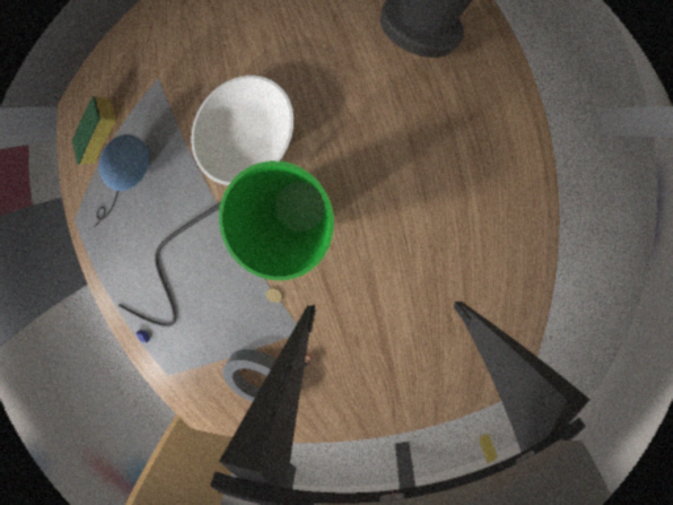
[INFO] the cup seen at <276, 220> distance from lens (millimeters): 217
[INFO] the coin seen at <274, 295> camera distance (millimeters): 253
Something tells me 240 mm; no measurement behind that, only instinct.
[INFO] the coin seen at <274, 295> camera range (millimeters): 253
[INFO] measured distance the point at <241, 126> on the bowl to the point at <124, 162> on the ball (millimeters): 142
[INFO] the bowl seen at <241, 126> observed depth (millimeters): 193
